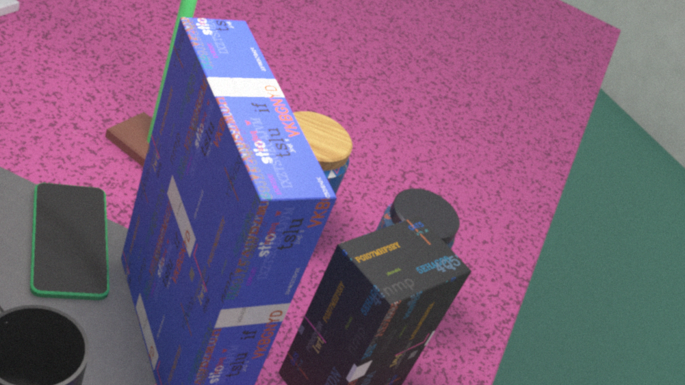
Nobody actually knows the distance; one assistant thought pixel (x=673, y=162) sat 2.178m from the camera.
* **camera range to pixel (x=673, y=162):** 2.898m.
